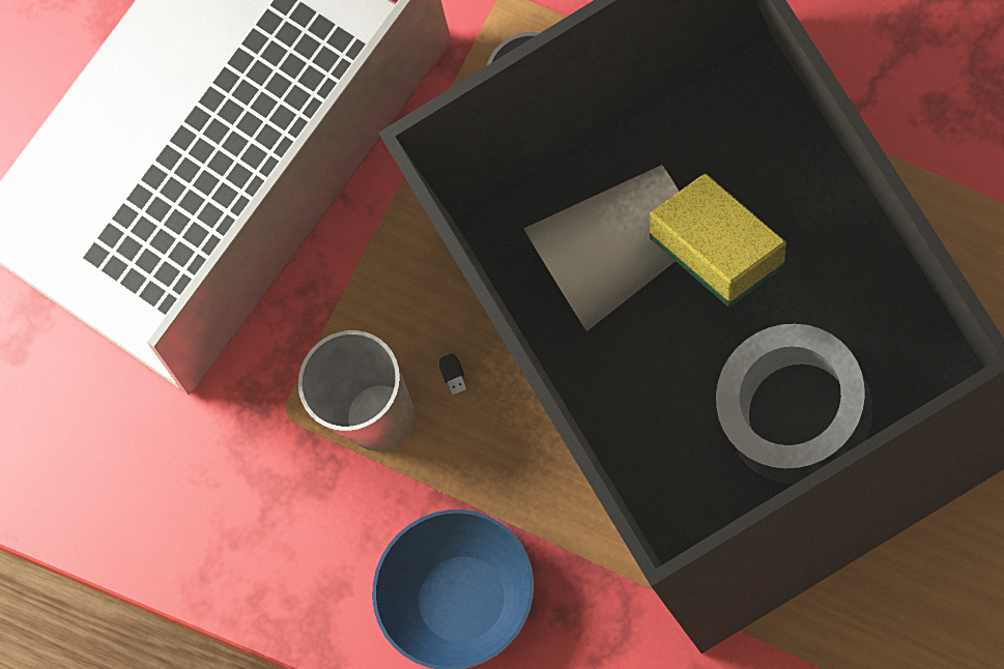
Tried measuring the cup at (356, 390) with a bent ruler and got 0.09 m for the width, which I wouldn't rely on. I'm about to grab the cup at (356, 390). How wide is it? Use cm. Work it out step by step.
Distance ≈ 349.6 cm
Opposite edges: (306, 356), (414, 417)
Span in the image = √((414 − 306)² + (417 − 356)²) = 124 px
Focal length ≈ 4670 px
Actual span = distance × span in the image / focal length = 349.6 × 124 / 4670 = 9.3 cm
